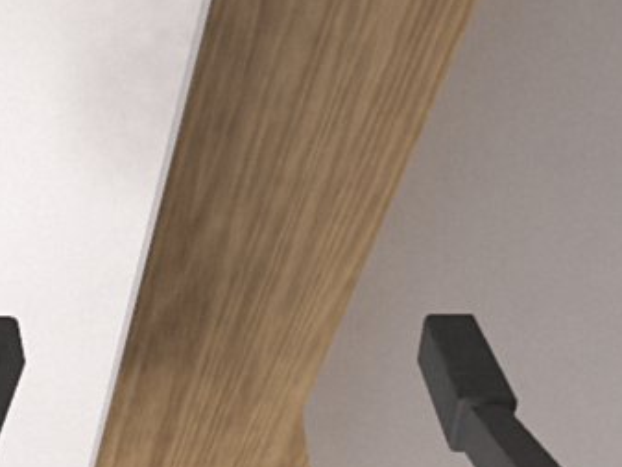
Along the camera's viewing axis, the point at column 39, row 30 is 5.5 inches out.
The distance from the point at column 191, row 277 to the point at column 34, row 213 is 34.5 inches.
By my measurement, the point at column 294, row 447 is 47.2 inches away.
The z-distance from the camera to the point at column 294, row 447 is 47.2 inches.
